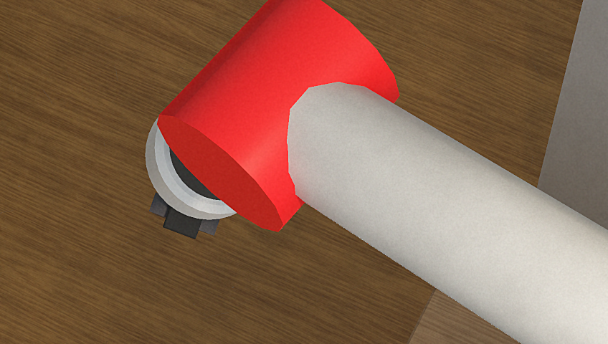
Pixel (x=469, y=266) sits 77cm from the camera.
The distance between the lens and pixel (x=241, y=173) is 83cm.
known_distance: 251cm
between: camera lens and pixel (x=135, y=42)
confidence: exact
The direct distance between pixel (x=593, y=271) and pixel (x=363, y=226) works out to 13cm.
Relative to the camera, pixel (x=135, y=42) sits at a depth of 251cm.
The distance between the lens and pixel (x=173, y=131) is 94cm.
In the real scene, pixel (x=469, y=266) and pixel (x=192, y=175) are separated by 26cm, point to point.
